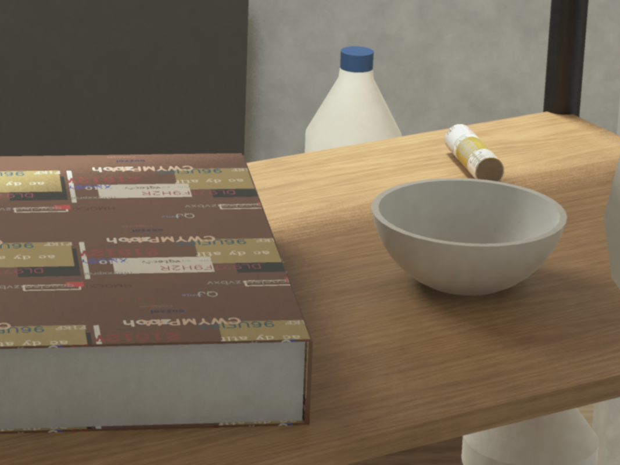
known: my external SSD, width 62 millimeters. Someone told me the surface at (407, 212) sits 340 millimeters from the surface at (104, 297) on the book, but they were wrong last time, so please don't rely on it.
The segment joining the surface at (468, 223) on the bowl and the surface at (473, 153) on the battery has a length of 98 millimeters.
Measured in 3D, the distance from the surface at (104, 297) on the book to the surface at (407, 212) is 187 millimeters.
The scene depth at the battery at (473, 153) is 1203 millimeters.
